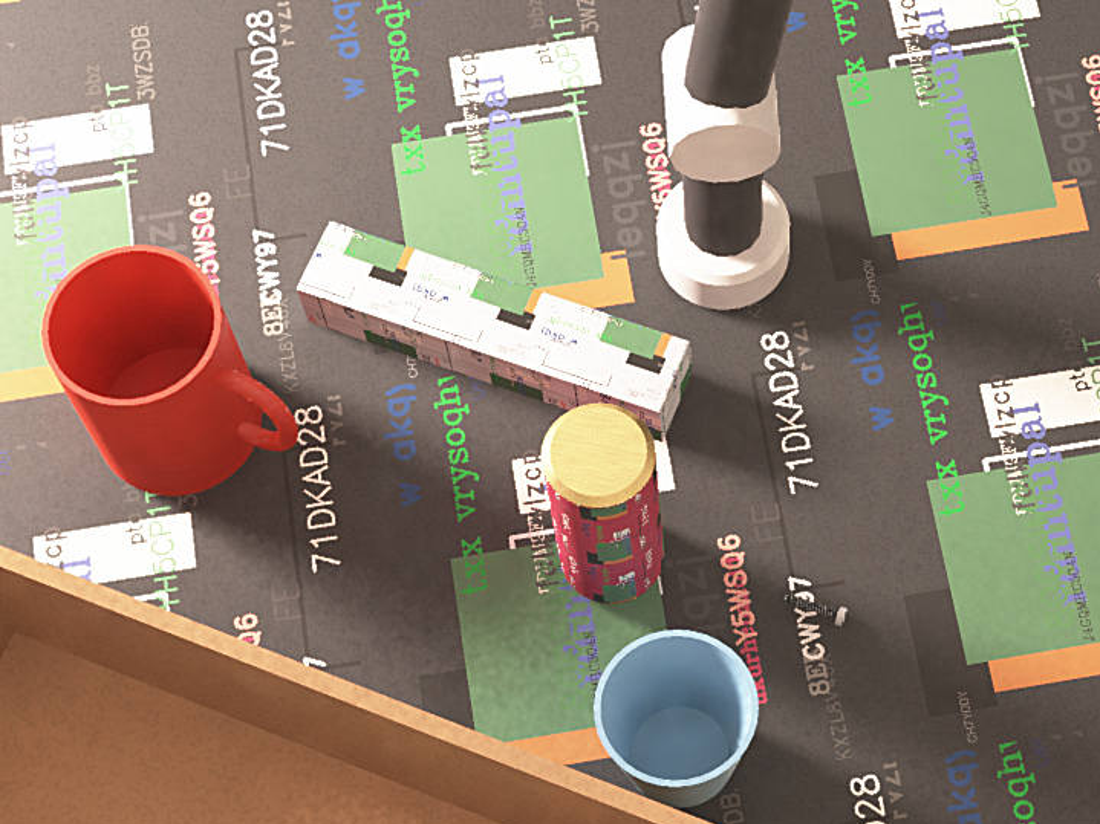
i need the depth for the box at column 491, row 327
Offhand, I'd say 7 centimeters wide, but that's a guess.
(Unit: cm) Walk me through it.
Real size ≈ 5.3 cm
Opposite edges: (478, 377), (510, 282)
Size in the image = √((510 - 478)² + (377 - 282)²) = 100 px
Focal length ≈ 2500 px
Distance = focal length · real size / size in the image = 2500 · 5.3 / 100 = 132.5 cm
